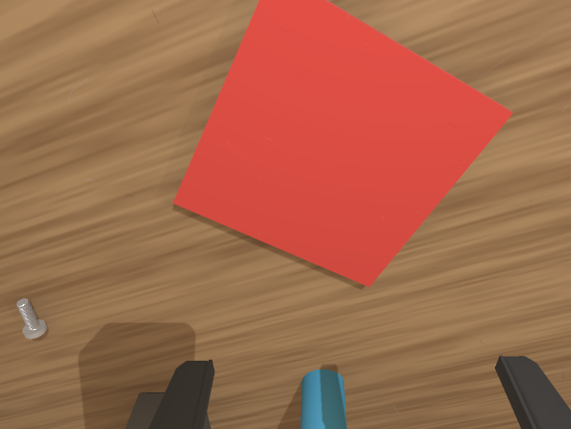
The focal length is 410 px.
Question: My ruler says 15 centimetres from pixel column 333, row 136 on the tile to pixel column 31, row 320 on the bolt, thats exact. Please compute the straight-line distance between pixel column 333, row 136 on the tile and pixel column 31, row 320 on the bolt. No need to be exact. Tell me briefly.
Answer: 15 centimetres, going by the figure you gave.

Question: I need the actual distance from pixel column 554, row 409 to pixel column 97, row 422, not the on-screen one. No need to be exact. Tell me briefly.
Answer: I get 23 centimetres.

